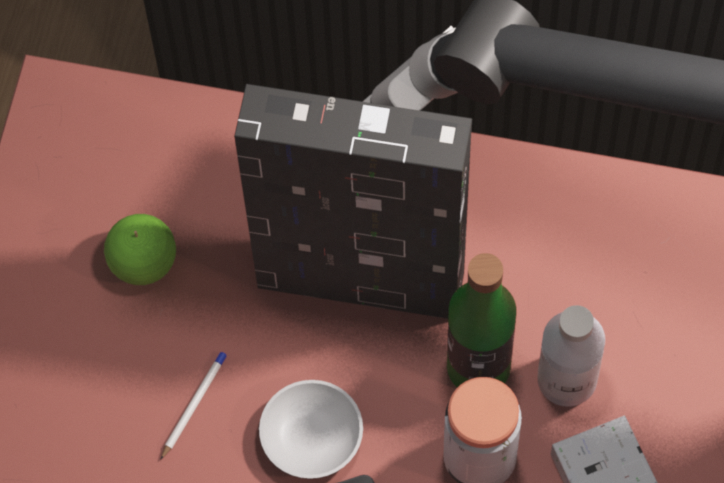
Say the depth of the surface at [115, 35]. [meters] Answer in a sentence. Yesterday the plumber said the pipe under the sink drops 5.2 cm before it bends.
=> Its depth is about 3.41 m.
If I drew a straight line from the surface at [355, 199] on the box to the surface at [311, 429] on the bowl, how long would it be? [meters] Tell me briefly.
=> Approximately 0.27 m.
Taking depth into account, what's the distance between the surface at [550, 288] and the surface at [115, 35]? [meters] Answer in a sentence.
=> The distance is about 1.29 m.
